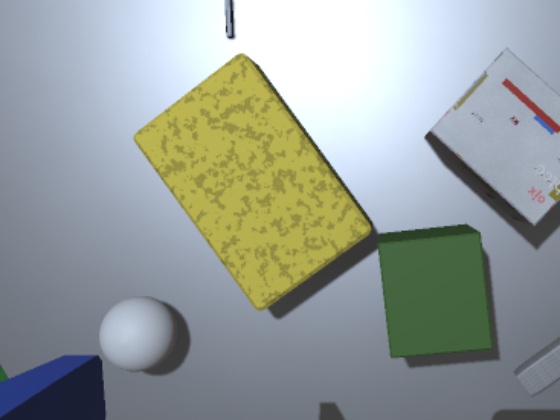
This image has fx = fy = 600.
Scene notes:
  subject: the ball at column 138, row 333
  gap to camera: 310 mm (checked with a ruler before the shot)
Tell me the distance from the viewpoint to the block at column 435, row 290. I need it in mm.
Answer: Approximately 267 mm
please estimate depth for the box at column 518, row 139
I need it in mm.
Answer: Approximately 258 mm
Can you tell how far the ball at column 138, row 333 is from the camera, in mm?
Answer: 310 mm
